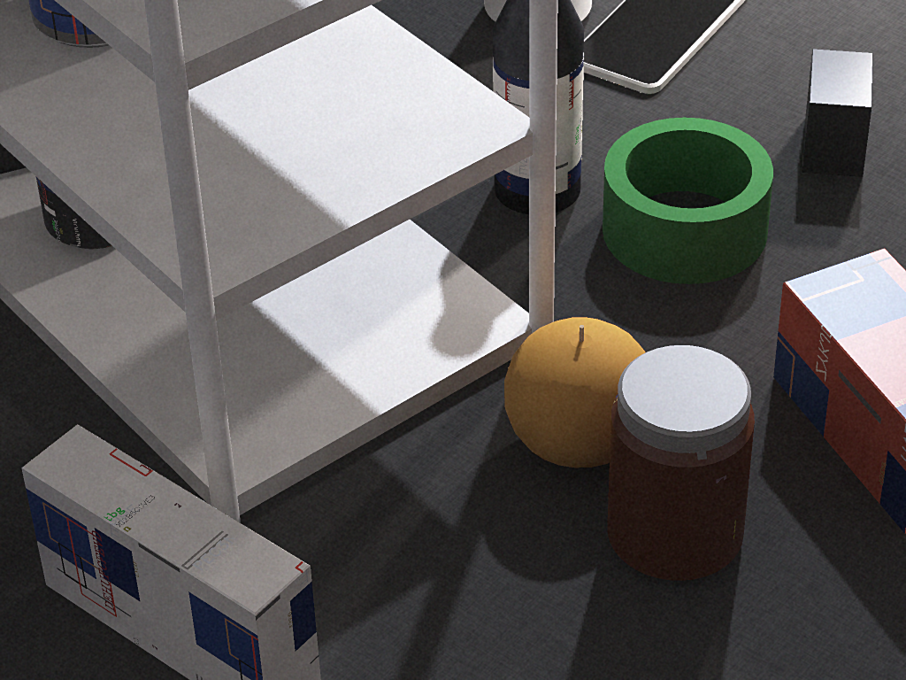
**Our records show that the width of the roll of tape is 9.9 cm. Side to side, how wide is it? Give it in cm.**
9.9 cm

